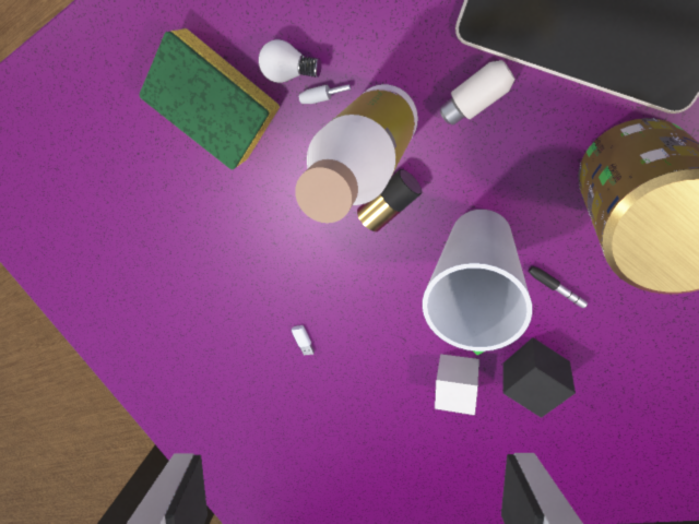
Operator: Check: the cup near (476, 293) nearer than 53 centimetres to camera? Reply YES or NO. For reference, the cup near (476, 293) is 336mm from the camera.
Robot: YES.
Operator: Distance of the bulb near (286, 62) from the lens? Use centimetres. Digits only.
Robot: 31.2
